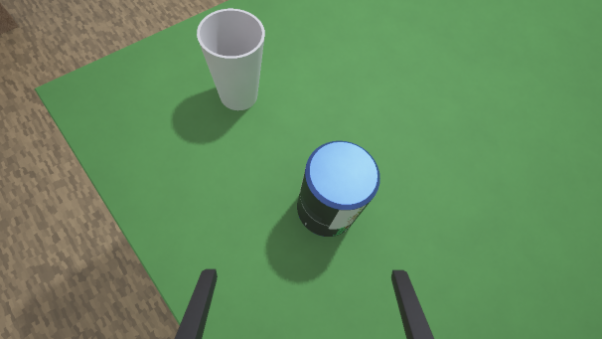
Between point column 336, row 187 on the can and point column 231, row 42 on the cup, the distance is 0.247 meters.
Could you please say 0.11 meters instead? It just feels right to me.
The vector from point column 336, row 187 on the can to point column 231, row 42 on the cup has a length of 0.247 meters.
